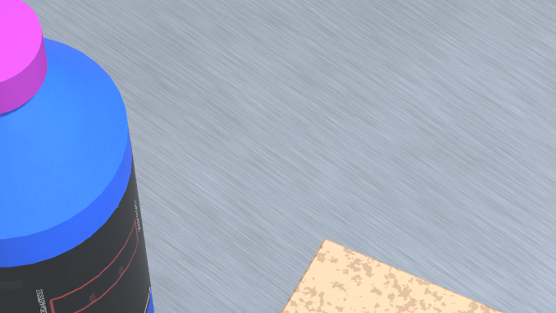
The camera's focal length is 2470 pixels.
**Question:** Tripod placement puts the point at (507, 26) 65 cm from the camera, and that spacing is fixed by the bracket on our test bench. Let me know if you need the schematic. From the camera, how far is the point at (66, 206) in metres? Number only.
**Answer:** 0.525

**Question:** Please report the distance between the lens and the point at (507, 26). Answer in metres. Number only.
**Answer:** 0.65

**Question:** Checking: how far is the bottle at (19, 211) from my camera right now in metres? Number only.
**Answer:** 0.522

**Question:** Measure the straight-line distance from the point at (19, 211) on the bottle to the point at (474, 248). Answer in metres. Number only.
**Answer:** 0.137

